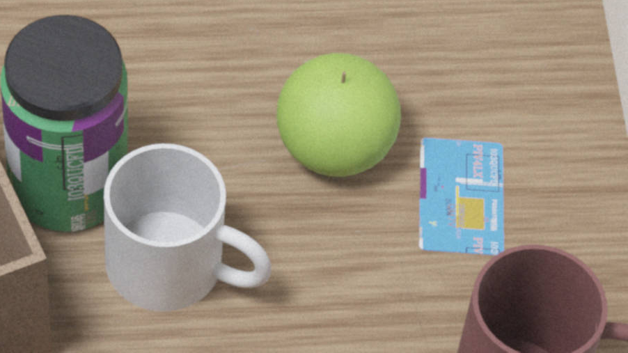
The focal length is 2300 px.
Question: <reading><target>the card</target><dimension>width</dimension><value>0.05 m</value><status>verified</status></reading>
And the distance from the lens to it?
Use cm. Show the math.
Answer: Physical size ≈ 5.0 cm, as given
Edge pixels: (419, 196), (502, 197)
Apparent size = √((502 - 419)² + (197 - 196)²) = 83 px
Distance = focal length × physical size / apparent size = 2300 × 5.0 / 83 = 138.6 cm
